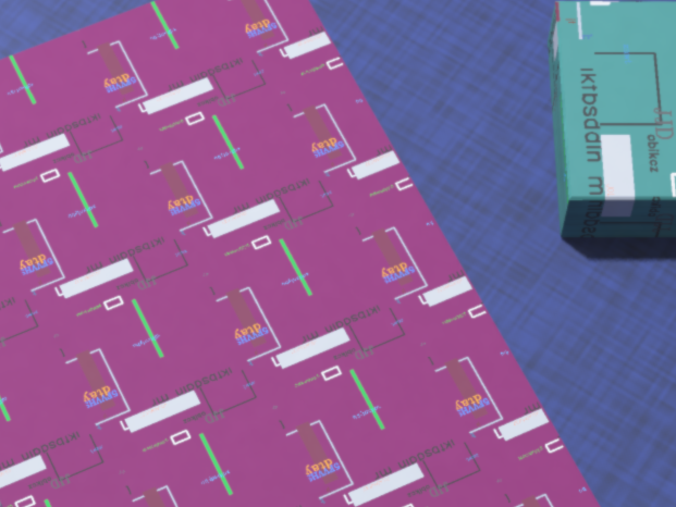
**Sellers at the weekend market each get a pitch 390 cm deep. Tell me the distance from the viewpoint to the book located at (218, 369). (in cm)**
72.5 cm

